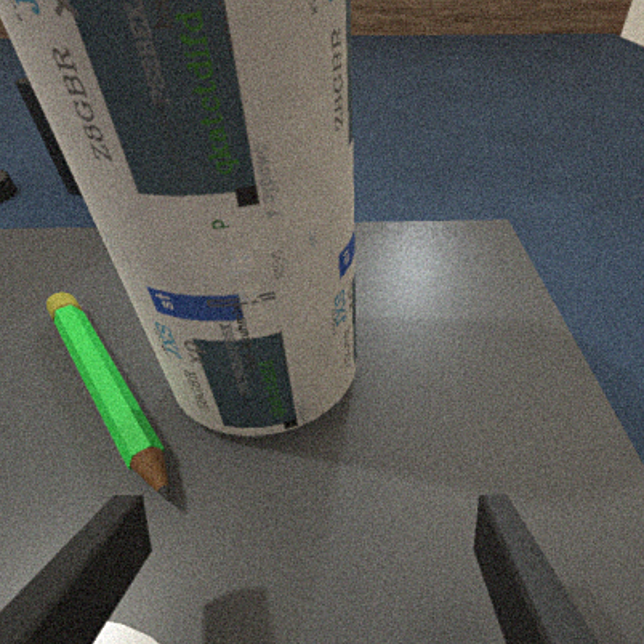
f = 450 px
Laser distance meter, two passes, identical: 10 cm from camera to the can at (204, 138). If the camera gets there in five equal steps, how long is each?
Going by the figure you gave, it's 2 cm.
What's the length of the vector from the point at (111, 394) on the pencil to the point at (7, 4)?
It comes to 12.1 cm.
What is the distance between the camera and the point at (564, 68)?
58.9 cm.
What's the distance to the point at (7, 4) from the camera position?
It's 9.6 cm away.
